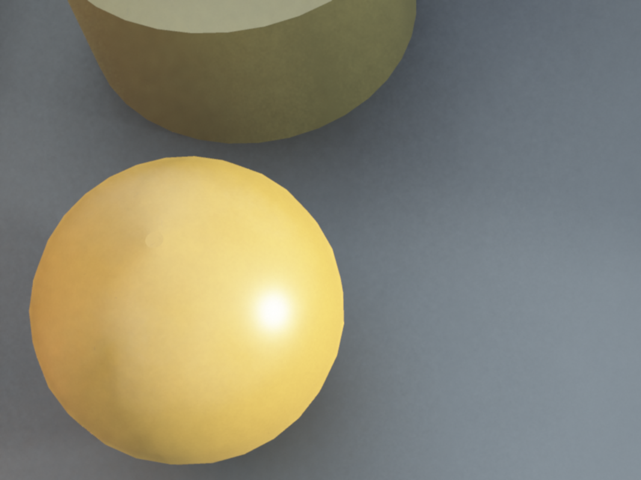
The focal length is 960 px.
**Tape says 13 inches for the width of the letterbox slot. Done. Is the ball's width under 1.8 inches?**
No.

